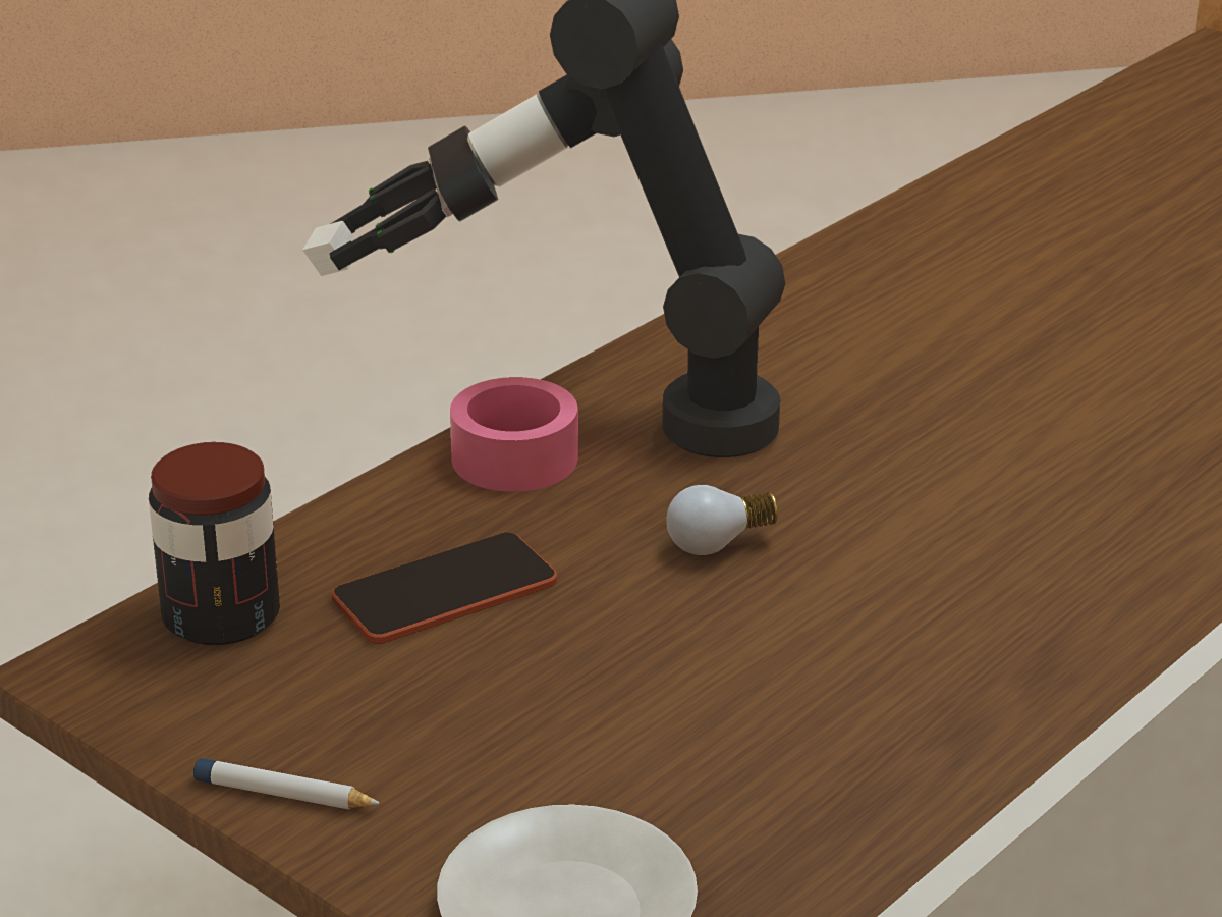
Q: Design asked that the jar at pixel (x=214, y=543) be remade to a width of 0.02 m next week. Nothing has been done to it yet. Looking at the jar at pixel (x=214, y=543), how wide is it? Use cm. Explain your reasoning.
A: Distance: about 172.7 cm
Endpoints: (154, 548), (274, 538)
Size in the image = sqrt((274 - 154)^2 + (548 - 538)^2) = 120 px
Focal length: about 2410 px
True size = distance * size in the image / focal length = 172.7 * 120 / 2410 = 8.6 cm
